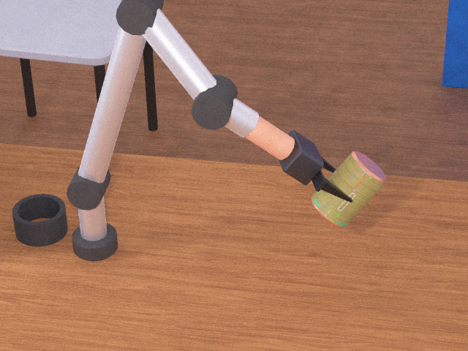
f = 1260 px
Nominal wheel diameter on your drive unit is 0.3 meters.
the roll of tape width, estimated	0.09 meters
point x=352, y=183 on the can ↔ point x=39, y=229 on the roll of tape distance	0.58 meters
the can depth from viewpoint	2.02 meters
